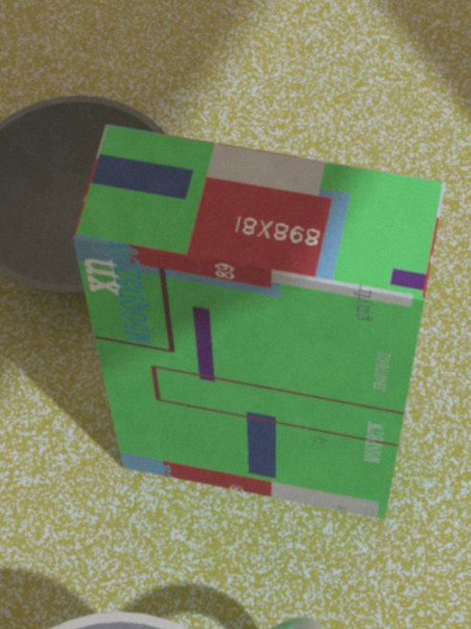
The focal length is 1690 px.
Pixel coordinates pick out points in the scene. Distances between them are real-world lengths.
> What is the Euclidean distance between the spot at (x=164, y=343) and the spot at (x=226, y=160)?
About 7 cm.
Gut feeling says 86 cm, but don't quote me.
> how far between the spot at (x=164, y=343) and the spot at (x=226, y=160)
Around 7 cm, point to point.
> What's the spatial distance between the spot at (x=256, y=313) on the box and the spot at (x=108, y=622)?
Roughly 10 cm in a straight line.
